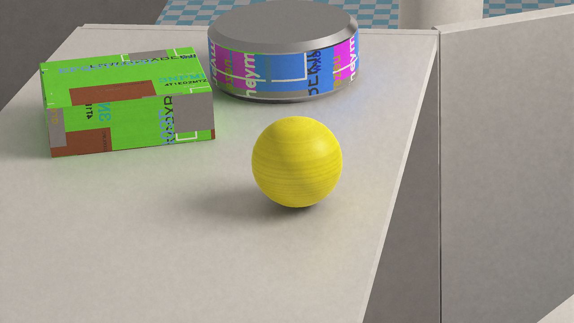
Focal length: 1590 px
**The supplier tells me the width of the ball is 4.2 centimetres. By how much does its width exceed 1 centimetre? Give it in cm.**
3.2 centimetres

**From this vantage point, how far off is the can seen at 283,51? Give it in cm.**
roughly 86.4 centimetres

